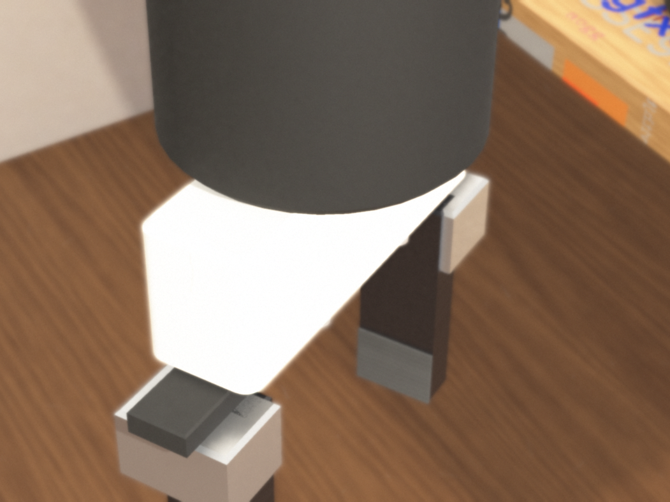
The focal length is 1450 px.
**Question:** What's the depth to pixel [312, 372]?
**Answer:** 171.9 centimeters.

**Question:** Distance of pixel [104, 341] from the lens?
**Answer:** 175.6 centimeters.

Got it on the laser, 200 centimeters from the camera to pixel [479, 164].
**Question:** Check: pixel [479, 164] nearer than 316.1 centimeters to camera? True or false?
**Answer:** True.

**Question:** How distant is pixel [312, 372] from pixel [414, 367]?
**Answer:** 133.5 centimeters.

